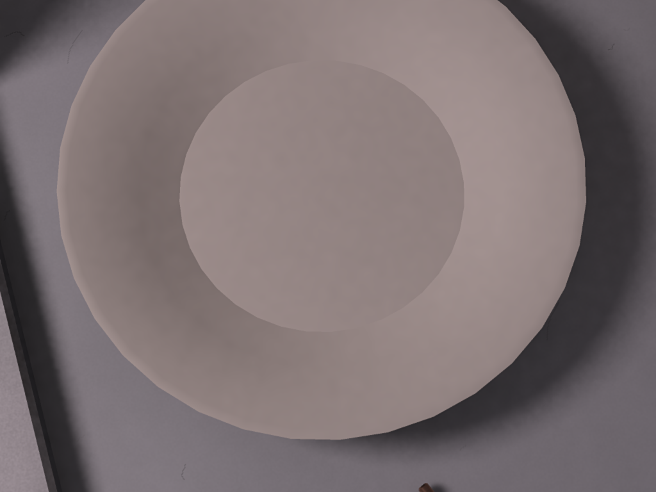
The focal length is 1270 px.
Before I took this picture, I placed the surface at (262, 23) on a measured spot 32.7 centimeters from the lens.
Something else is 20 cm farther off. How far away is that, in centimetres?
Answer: 52.7 cm
